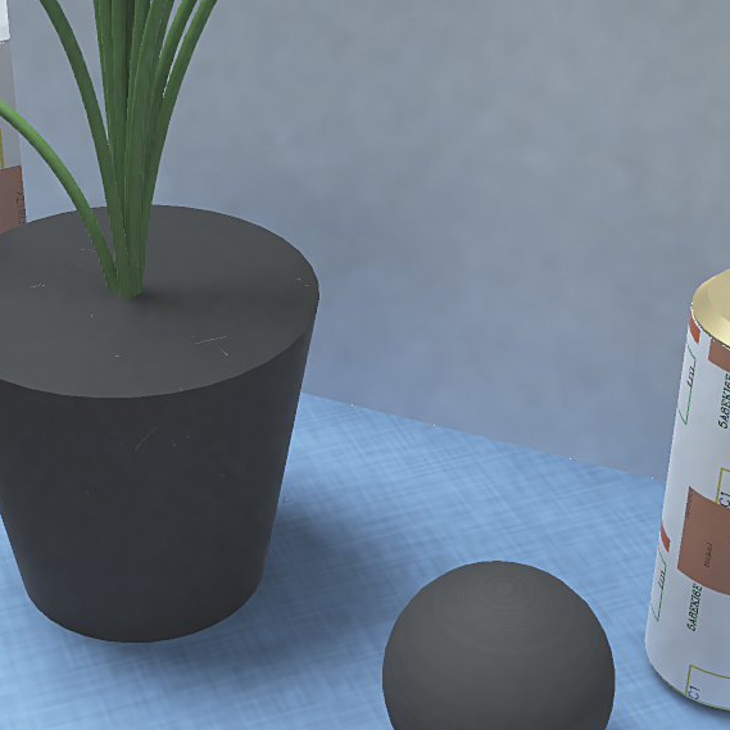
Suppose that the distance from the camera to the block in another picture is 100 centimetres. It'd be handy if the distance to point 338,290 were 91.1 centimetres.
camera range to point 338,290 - 65.3 centimetres
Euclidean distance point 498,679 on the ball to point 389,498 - 16.5 centimetres
